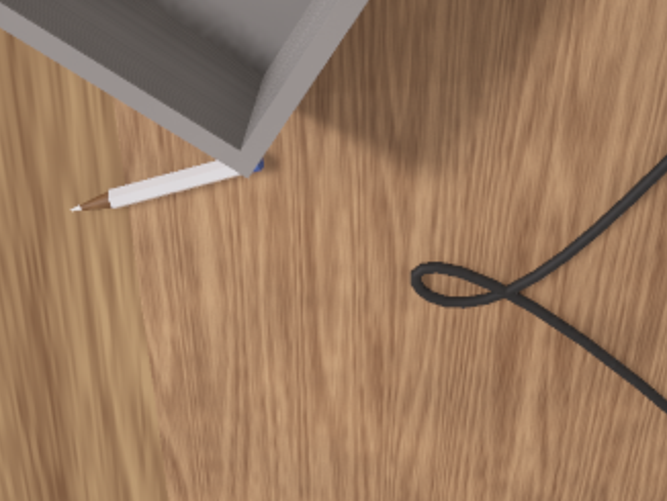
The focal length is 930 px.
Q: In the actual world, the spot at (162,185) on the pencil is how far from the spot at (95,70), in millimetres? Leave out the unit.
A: 99
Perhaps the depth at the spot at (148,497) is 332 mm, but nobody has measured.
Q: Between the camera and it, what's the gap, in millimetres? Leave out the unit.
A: 501
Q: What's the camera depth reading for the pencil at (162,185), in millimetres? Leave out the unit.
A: 397
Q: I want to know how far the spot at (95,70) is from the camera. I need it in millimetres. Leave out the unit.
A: 304
